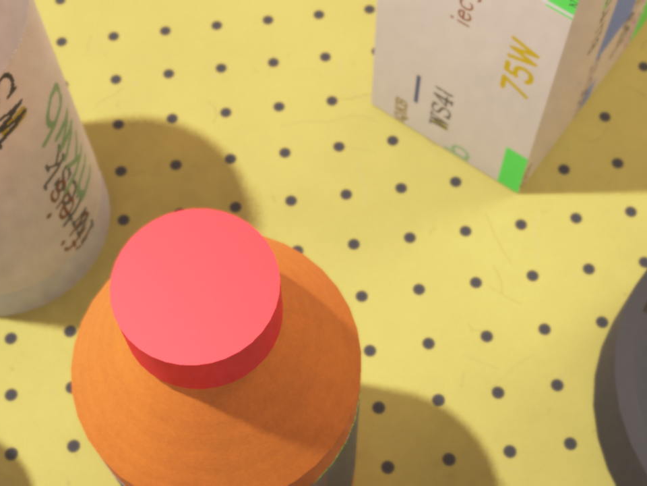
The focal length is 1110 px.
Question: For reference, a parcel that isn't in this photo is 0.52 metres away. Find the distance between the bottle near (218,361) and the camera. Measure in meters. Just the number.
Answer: 0.19

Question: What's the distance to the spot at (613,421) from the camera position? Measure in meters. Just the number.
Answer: 0.296

